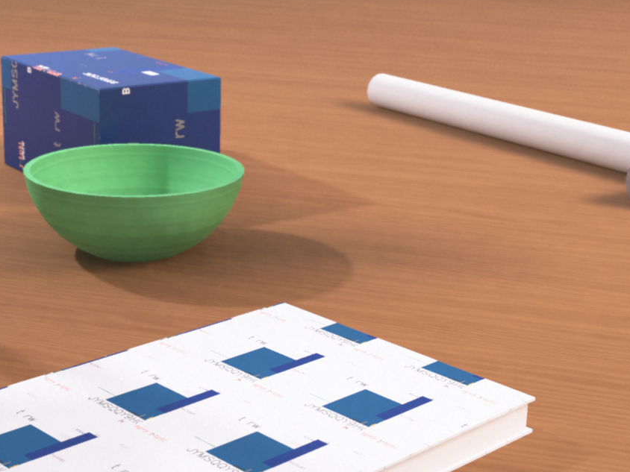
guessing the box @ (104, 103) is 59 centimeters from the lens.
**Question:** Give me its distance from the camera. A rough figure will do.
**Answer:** 69 centimeters

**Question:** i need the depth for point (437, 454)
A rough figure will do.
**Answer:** 42 centimeters

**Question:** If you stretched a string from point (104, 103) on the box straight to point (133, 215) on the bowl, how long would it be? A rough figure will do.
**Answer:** 12 centimeters

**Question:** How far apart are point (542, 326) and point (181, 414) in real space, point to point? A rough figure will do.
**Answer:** 19 centimeters

